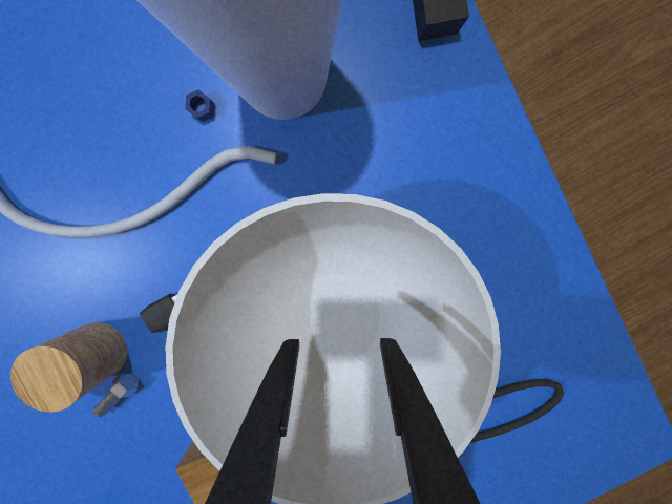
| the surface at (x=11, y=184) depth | 17 cm. |
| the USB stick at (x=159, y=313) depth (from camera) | 17 cm. |
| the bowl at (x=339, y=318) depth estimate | 18 cm. |
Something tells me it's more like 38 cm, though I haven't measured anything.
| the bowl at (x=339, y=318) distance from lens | 18 cm. |
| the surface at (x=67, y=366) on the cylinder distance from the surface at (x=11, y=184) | 11 cm. |
